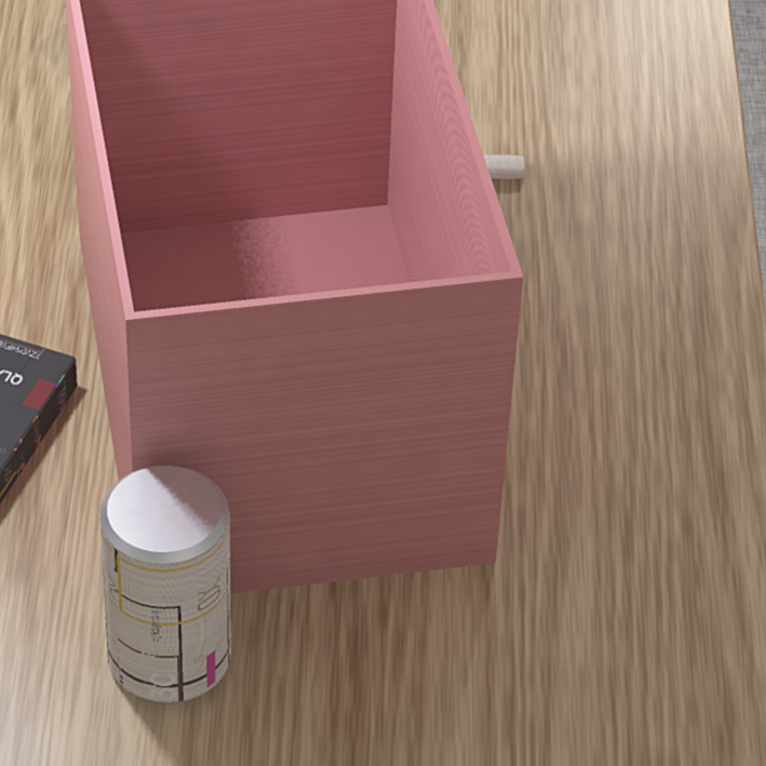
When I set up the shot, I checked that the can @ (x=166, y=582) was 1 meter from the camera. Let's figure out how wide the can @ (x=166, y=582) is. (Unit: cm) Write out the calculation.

Distance = 100.0 cm (given)
Opposite edges: (104, 584), (229, 584)
Span in pixels = 229 - 104 = 125 px
Focal length ≈ 2730 px
Physical span = distance · span in pixels / focal length = 100.0 · 125 / 2730 = 4.6 cm
